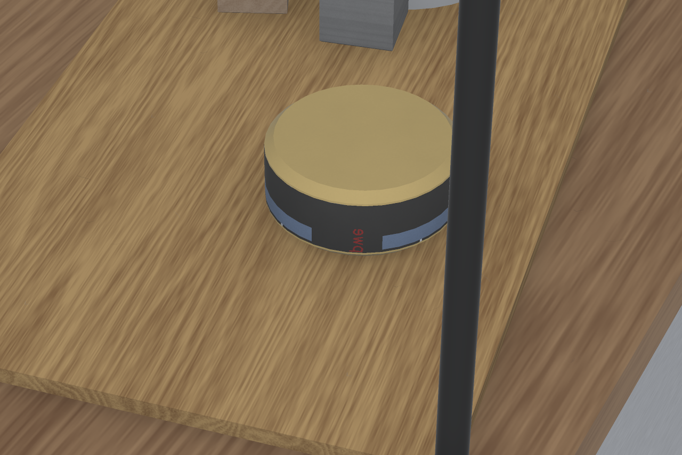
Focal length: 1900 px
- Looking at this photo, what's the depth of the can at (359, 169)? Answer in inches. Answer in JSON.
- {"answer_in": 31.3}
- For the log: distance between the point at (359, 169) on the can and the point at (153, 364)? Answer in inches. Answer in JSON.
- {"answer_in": 4.8}
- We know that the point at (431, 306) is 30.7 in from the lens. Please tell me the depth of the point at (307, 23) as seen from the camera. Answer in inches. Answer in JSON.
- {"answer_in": 37.2}
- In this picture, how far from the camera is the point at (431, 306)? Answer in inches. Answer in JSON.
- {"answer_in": 30.7}
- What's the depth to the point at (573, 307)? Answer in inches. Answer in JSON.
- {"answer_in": 31.2}
